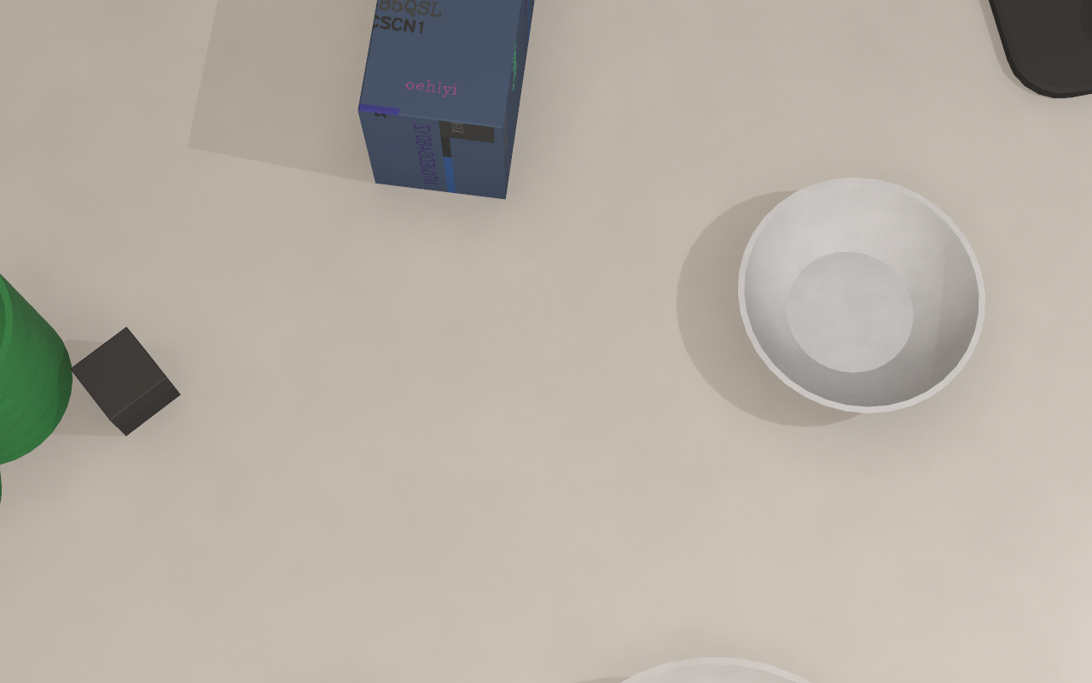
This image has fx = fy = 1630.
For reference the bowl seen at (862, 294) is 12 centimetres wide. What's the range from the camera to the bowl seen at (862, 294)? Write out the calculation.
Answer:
Real span ≈ 12.0 cm (given)
Edge pixels: (738, 295), (984, 295)
Apparent span = 984 - 738 = 246 px
Depth = focal length × real span / apparent span = 1630 × 12.0 / 246 = 79.5 cm
